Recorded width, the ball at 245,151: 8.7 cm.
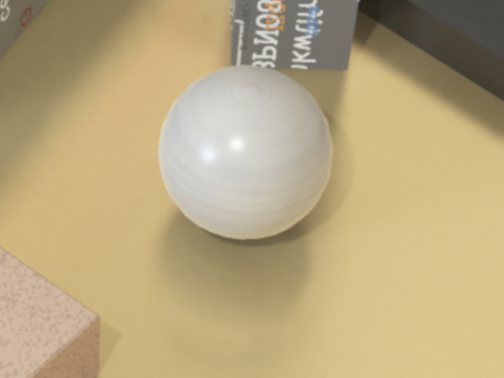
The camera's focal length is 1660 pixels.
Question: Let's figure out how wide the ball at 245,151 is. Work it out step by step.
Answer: Physical span = 8.7 cm (your figure)
There's nothing to calculate: the width is 8.7 cm.
